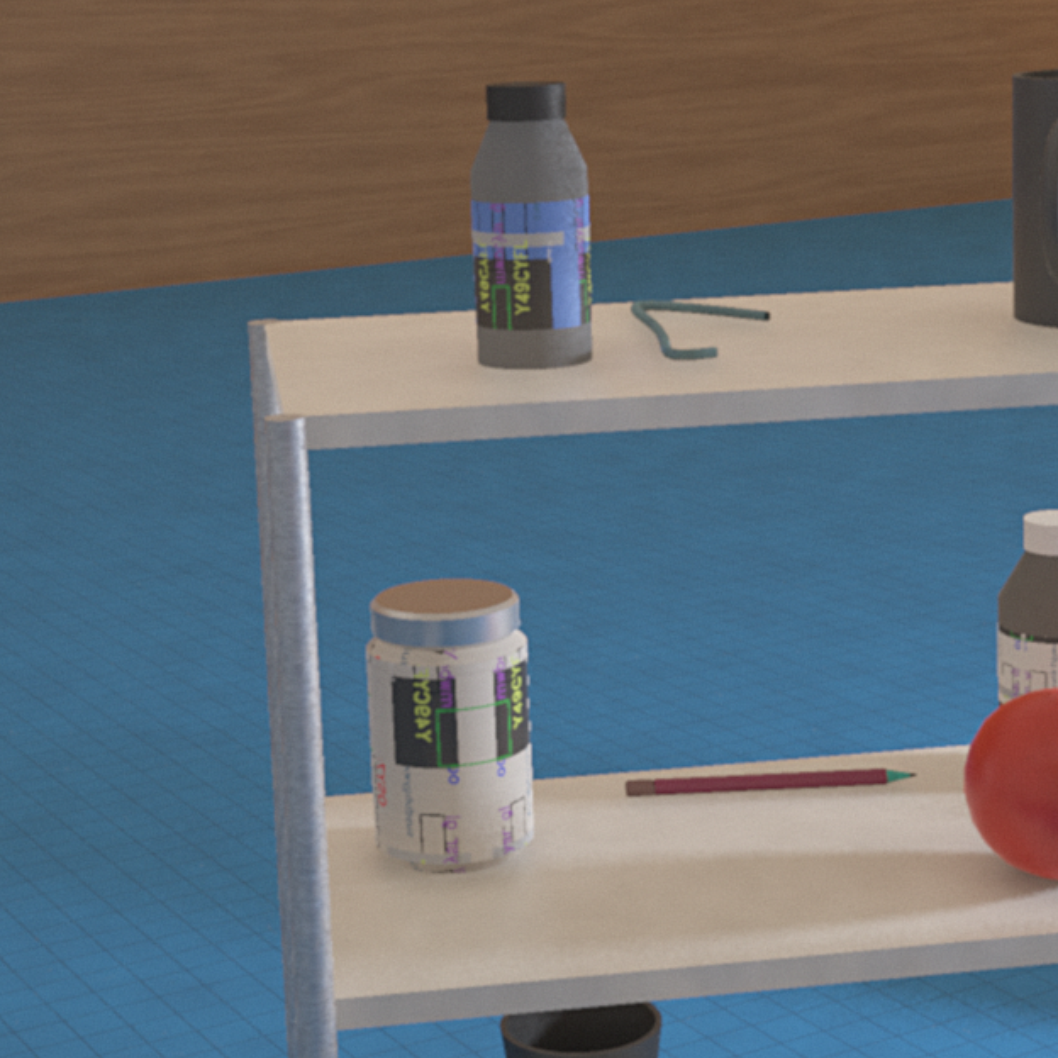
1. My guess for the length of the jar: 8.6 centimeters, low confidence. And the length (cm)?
11.7 centimeters
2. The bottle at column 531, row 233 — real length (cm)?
10.6 centimeters
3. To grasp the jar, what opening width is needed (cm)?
6.3 centimeters
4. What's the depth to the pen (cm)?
115.8 centimeters
